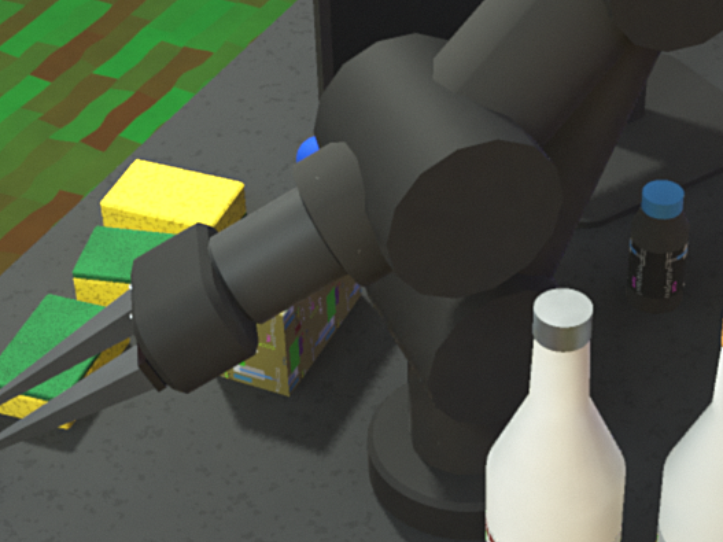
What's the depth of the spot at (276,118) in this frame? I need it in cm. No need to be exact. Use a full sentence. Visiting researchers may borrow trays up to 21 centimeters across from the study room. The depth of the spot at (276,118) is 160 centimeters.
